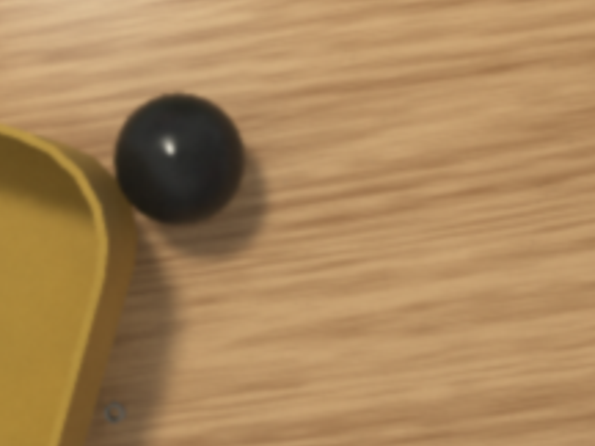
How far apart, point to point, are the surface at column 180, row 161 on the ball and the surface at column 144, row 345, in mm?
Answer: Approx. 113 millimetres
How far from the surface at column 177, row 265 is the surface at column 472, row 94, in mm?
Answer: Approx. 170 millimetres
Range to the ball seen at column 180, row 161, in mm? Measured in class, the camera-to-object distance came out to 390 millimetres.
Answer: 390 millimetres
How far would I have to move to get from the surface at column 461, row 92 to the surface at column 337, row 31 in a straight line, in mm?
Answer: Approx. 67 millimetres
